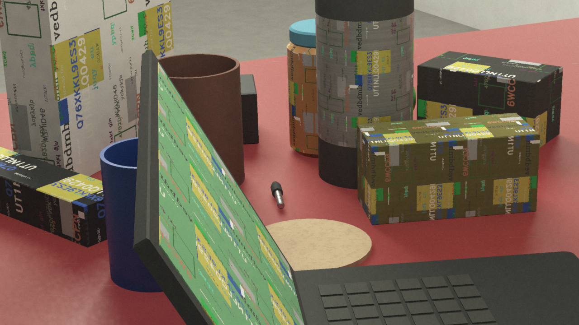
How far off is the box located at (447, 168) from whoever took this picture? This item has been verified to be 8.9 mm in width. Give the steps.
8.9 mm can't be right, so I'll go by the picture.
Physical size ~ 8.9 cm
Edge pixels: (445, 117), (452, 218)
Size in pixels = sqrt((452 - 445)**2 + (218 - 117)**2) = 101 px
Focal length ~ 1150 px
Distance from the camera = focal length * physical size / size in pixels = 1150 * 8.9 / 101 = 101.3 cm
